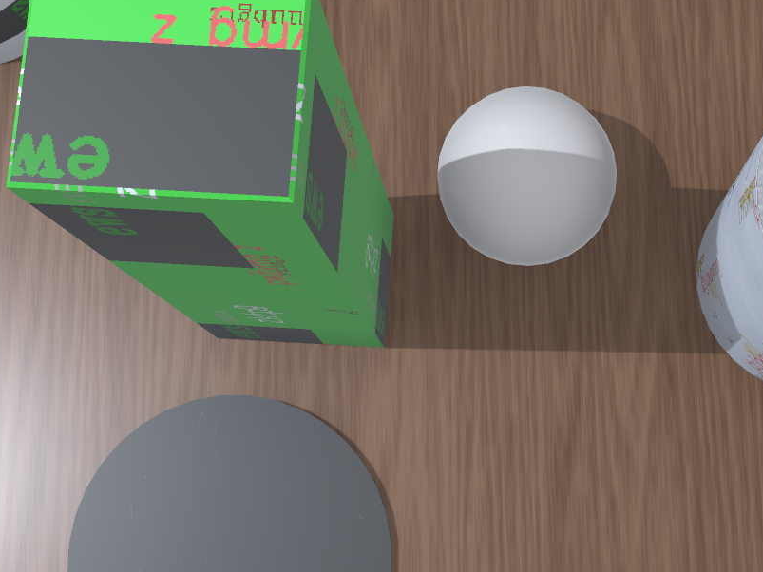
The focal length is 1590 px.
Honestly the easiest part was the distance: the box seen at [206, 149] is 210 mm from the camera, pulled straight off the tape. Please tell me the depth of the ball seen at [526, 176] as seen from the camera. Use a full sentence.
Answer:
The z-distance from the camera to the ball seen at [526, 176] is 331 mm.
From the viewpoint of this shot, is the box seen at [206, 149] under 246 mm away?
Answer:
Yep
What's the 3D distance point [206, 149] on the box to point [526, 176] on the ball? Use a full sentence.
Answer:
The straight-line distance between point [206, 149] on the box and point [526, 176] on the ball is 129 mm.
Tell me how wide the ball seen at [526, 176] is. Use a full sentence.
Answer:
The width of the ball seen at [526, 176] is 38 mm.
